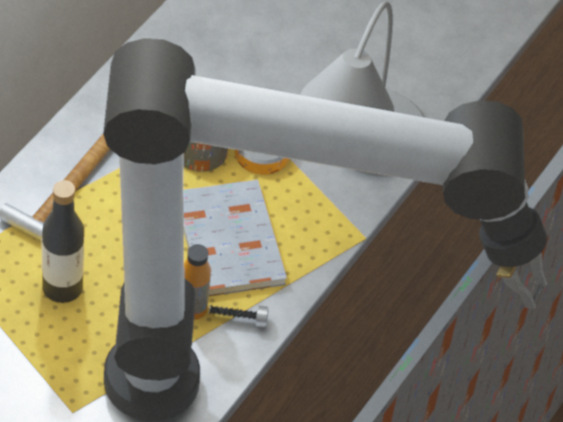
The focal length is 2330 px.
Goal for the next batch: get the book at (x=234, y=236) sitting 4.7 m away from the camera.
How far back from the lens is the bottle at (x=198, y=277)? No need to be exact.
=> about 3.3 m
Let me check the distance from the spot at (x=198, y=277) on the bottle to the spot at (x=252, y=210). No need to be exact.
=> about 0.2 m
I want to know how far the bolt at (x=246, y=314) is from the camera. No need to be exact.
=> about 3.4 m
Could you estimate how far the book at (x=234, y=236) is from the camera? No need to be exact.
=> about 3.5 m
